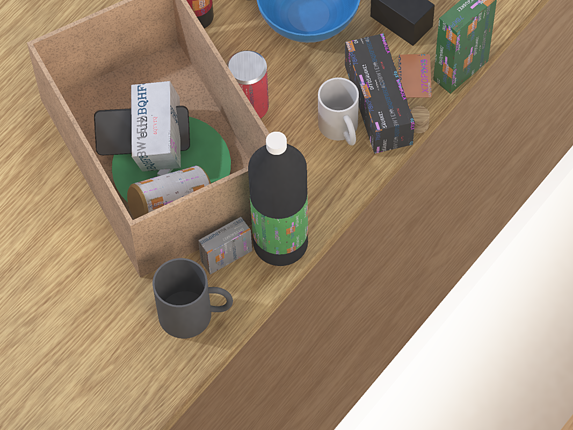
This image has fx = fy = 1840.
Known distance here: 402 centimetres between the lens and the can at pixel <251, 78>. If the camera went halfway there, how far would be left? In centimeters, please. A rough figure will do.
Going by the figure you gave, it's 201 centimetres.
